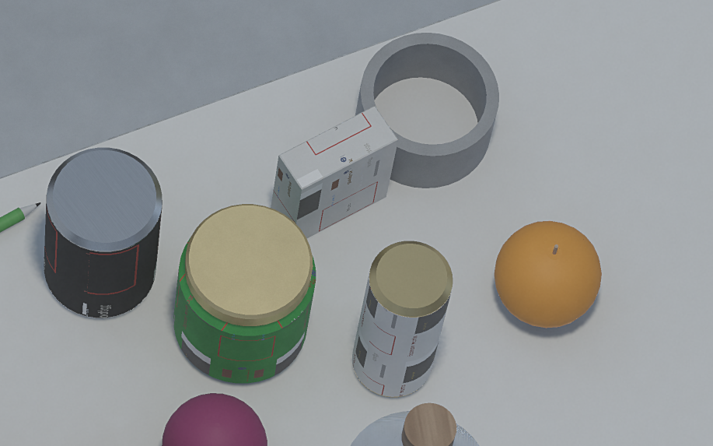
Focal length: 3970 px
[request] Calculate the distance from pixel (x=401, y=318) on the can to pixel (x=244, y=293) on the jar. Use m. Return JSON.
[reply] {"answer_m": 0.1}
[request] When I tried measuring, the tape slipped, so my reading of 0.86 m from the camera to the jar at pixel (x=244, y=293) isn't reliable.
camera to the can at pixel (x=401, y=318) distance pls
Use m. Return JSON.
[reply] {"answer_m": 2.49}
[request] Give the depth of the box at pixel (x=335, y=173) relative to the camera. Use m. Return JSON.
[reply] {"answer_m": 2.58}
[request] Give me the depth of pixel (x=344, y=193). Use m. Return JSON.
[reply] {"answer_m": 2.62}
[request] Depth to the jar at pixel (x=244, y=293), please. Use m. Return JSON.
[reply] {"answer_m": 2.51}
